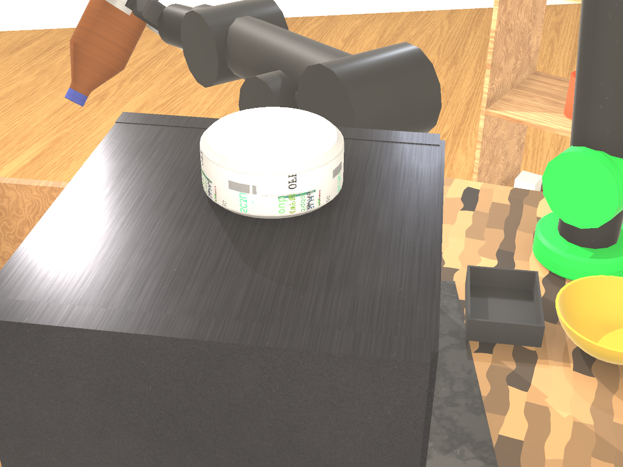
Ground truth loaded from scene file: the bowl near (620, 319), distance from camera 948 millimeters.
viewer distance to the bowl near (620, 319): 948 millimeters.
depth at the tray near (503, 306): 971 millimeters.
